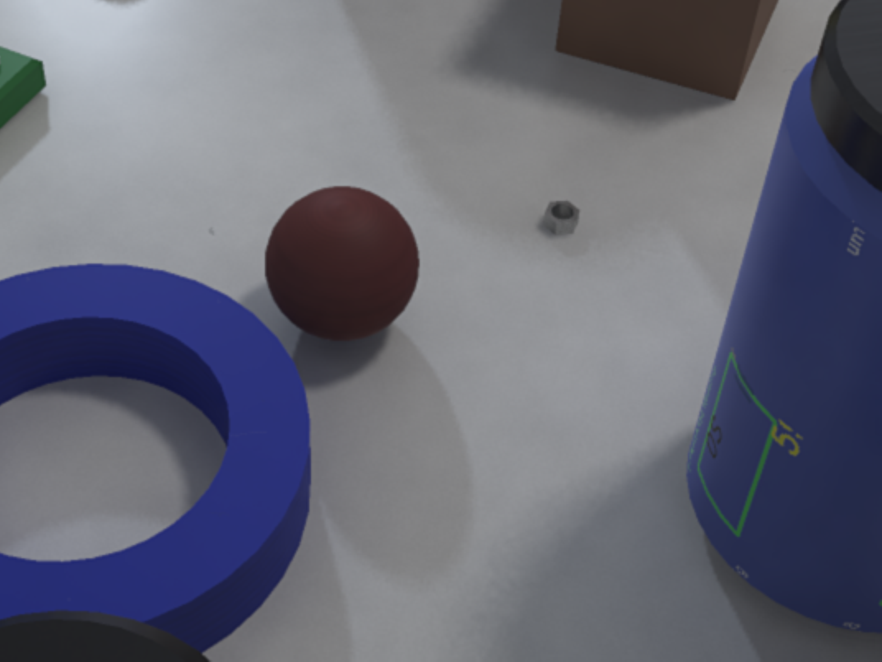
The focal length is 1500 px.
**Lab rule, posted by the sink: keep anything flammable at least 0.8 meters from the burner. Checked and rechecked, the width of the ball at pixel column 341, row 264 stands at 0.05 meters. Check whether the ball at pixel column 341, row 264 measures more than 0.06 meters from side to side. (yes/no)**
No.

